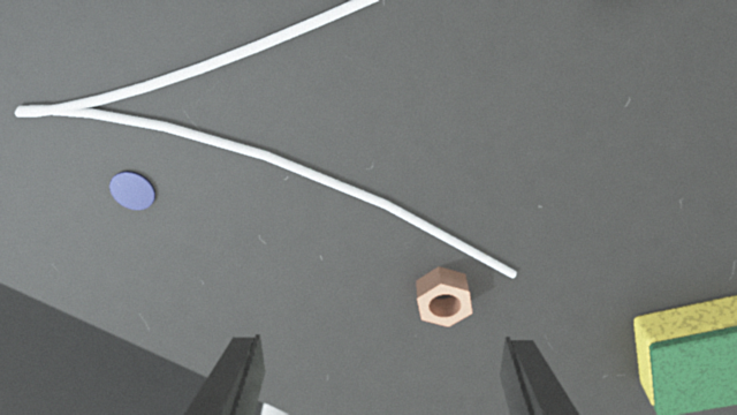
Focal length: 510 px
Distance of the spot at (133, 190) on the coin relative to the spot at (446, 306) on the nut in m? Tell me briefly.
About 0.165 m, straight-line.

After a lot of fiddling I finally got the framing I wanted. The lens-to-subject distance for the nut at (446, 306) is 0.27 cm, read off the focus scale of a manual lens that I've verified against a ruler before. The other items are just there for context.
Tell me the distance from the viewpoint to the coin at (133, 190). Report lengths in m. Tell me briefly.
Somewhere near 0.24 m.

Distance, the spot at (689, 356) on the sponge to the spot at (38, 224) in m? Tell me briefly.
The distance is about 0.331 m.

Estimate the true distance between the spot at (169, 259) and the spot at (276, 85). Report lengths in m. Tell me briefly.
That's roughly 0.114 m.

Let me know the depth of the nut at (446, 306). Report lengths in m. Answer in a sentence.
It looks closer to 0.27 m, so I'd double-check that 0.27 cm.

